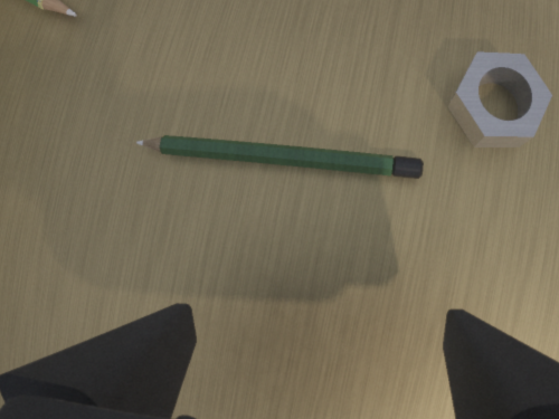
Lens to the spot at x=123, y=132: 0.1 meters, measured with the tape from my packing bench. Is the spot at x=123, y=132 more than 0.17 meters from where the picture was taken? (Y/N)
N

